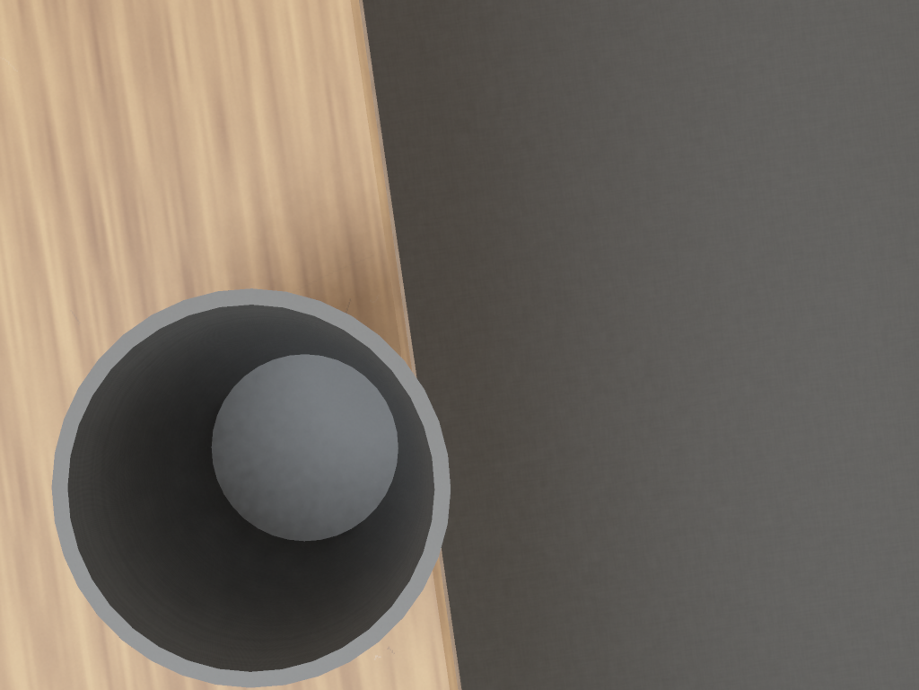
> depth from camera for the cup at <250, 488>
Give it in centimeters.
Its depth is about 42.9cm.
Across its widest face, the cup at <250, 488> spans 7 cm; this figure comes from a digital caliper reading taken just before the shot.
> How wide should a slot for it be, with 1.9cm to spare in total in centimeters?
That would be 8.9cm.
